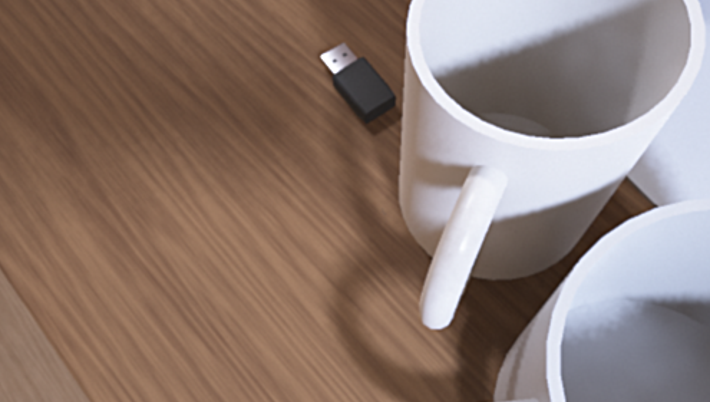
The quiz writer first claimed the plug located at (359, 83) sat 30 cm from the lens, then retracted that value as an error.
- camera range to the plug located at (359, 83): 28 cm
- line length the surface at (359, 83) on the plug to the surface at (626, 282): 13 cm
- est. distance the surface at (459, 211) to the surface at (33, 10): 25 cm
